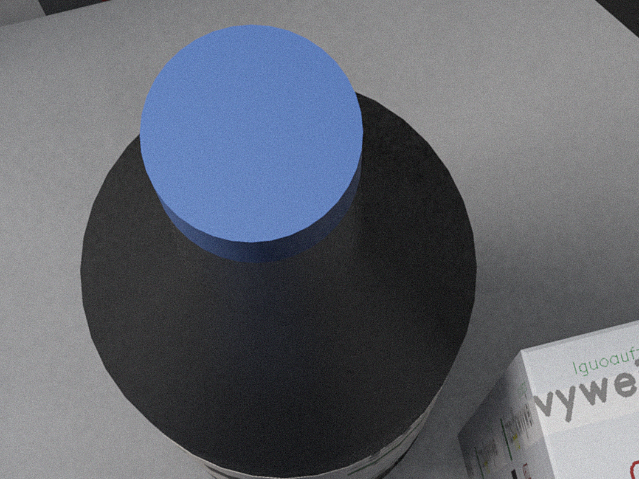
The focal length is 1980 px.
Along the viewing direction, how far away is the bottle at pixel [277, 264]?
28.8 centimeters

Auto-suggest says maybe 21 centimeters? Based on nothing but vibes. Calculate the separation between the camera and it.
28.8 centimeters

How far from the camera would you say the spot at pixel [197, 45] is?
26.9 centimeters

